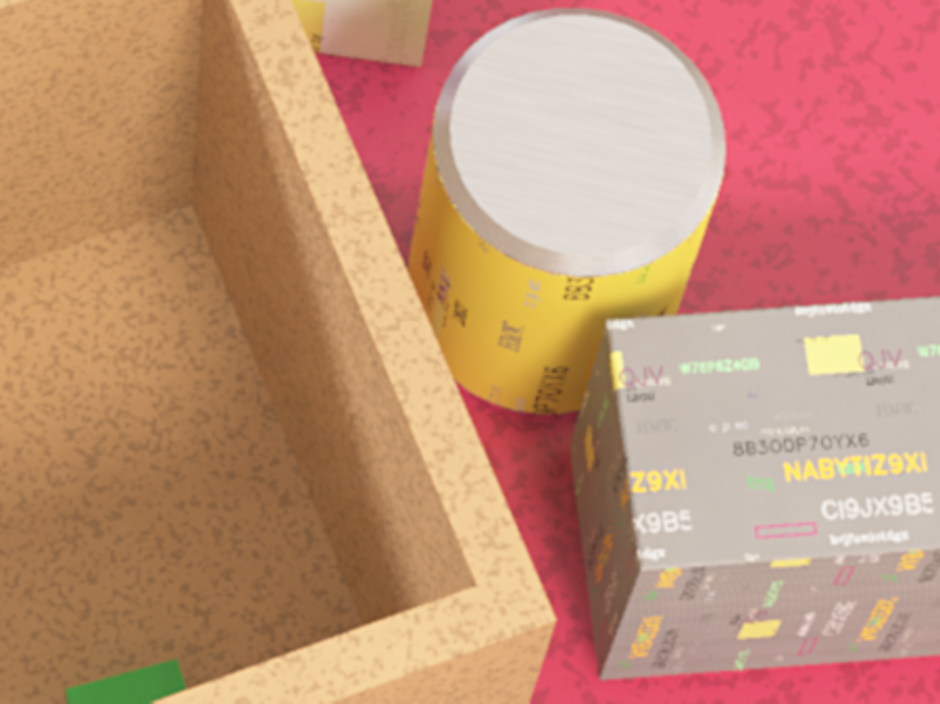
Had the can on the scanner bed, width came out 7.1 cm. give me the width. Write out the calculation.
True size = 7.1 cm (from the question)
No estimate is needed, so the answer is 7.1 cm.
